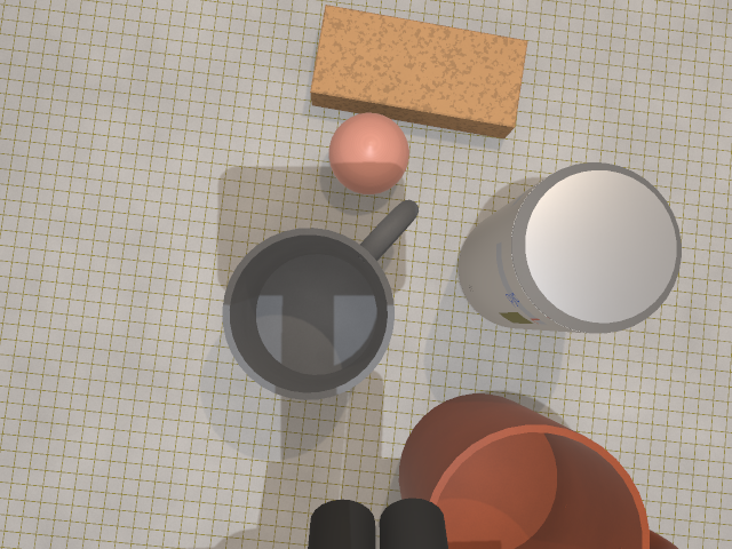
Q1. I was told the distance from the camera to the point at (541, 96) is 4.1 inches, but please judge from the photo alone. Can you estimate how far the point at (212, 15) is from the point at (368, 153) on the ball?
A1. roughly 5.2 inches

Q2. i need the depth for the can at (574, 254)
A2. roughly 9.6 inches

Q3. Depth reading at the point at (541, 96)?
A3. roughly 14.7 inches

